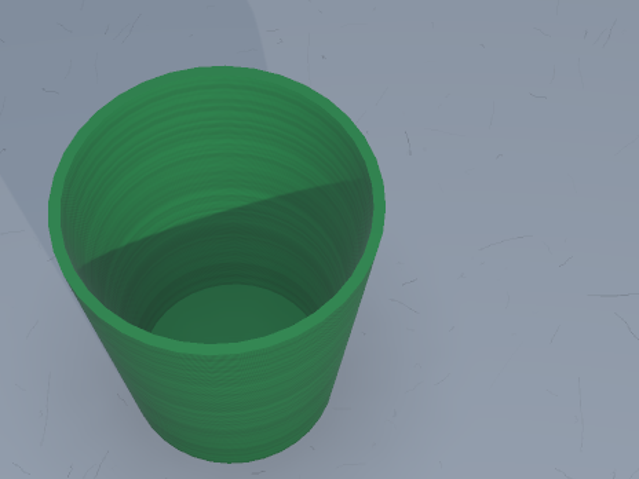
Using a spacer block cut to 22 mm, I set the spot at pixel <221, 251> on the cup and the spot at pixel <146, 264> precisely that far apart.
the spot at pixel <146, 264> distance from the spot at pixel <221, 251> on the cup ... 22 mm
